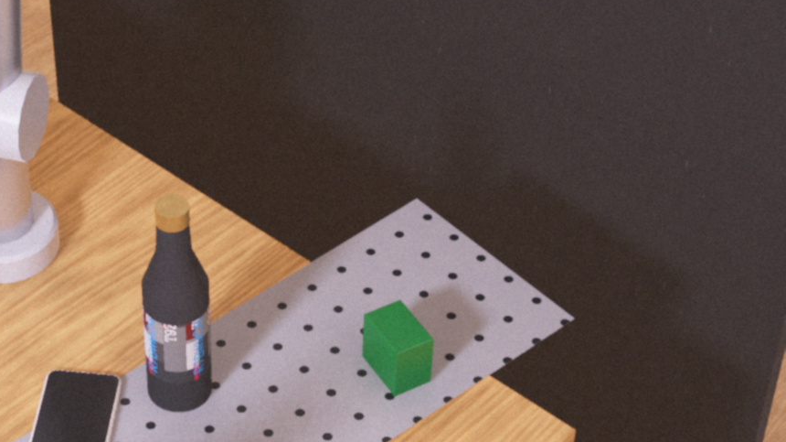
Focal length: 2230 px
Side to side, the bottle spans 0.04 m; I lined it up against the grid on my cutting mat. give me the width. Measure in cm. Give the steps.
Actual size = 4.0 cm (from the question)
So the width is 4.0 cm.
